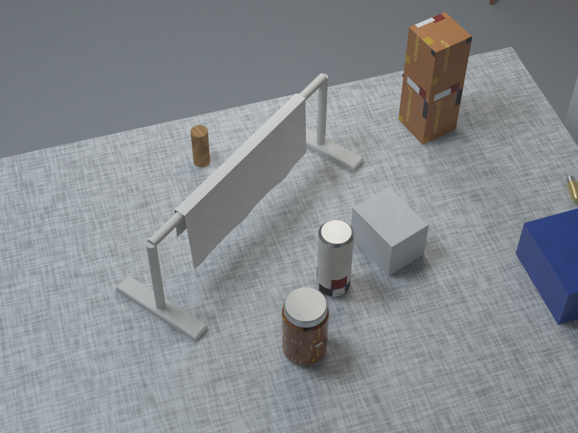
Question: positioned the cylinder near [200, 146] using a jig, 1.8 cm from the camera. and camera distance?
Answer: About 1.8 m, going by the photo. Is 1.8 cm a typo?

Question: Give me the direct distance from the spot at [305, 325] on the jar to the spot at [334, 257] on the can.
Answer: 0.13 m

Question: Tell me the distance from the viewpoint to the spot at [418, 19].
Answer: 3.3 m

